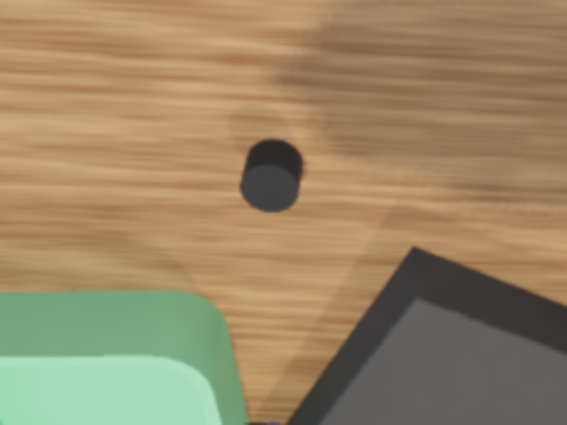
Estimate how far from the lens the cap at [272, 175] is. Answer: 10.4 in
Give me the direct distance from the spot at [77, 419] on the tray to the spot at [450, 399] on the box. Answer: 7.7 in
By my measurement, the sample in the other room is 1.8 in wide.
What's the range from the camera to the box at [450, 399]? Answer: 12.3 in
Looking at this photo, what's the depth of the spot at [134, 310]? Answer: 12.7 in
